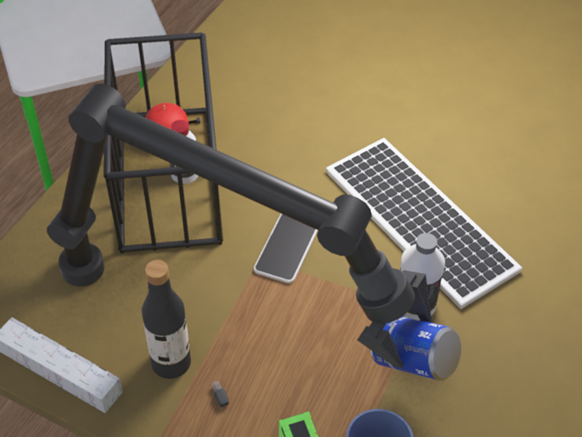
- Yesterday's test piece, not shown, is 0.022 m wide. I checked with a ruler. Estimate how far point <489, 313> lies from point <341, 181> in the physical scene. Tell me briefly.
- Roughly 0.35 m.
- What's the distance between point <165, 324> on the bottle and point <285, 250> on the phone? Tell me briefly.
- Straight line: 0.32 m.
